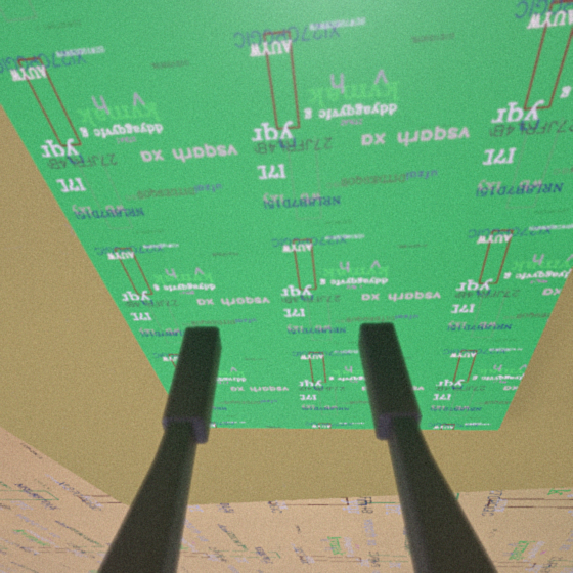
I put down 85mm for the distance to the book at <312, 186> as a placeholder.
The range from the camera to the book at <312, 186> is 135mm.
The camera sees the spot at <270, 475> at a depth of 319mm.
